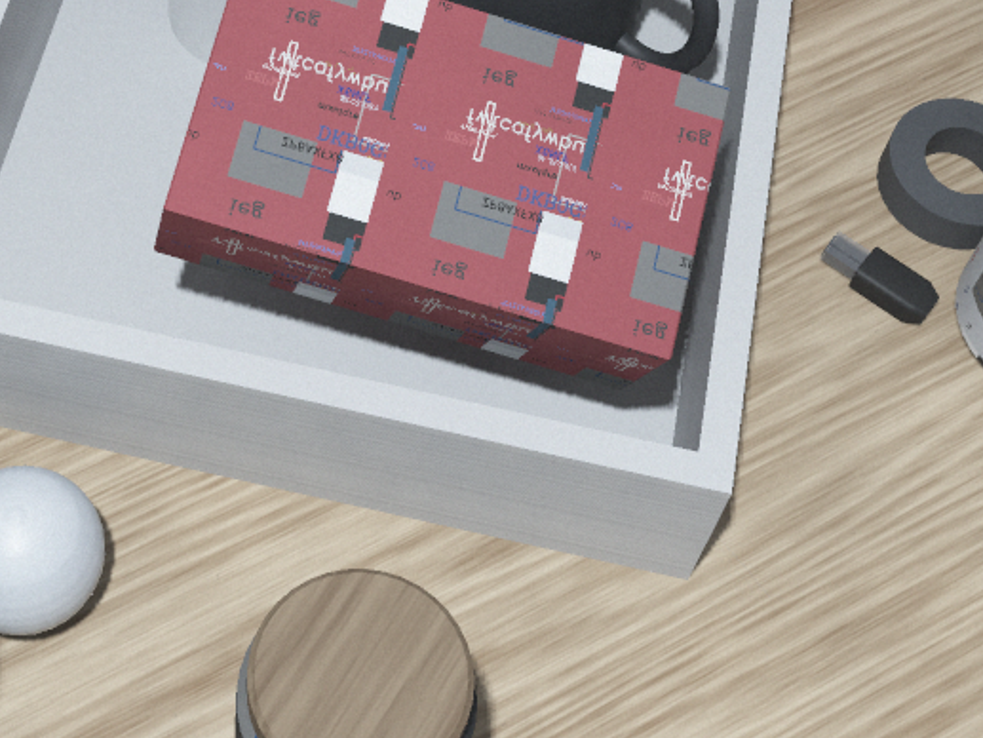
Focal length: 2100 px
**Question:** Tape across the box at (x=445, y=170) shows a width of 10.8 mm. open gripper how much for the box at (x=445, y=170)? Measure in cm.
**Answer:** It looks closer to 10.8 cm, so I'd double-check that 10.8 mm.

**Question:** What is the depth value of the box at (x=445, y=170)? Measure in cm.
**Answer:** 68.6 cm.

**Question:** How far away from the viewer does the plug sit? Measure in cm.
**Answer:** 81.1 cm.

